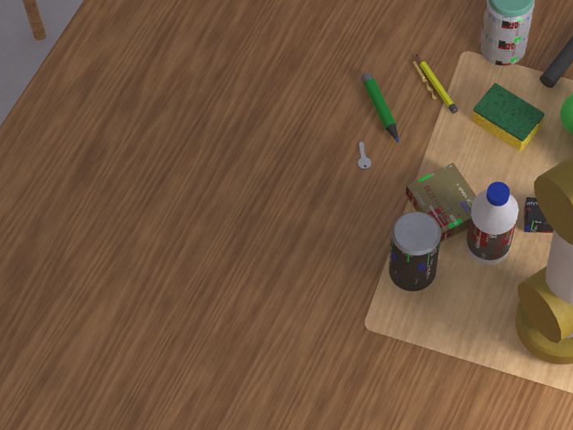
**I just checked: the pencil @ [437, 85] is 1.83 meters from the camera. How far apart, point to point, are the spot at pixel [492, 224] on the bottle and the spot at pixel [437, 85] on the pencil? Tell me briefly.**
Straight line: 0.25 meters.

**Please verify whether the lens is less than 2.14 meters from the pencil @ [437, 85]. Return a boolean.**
True

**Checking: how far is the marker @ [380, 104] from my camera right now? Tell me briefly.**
The depth is 1.81 meters.

